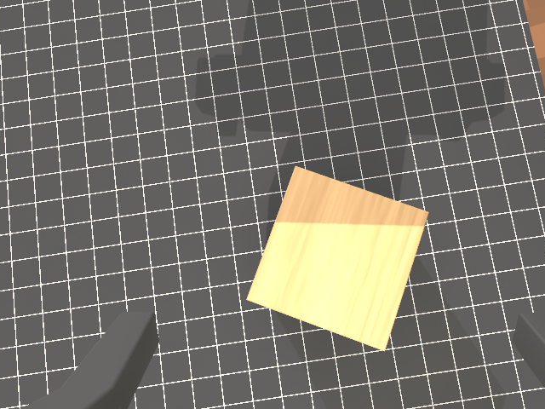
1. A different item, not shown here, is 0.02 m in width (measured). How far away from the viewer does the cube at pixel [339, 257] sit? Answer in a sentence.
The distance between the lens and the cube at pixel [339, 257] is 0.13 m.
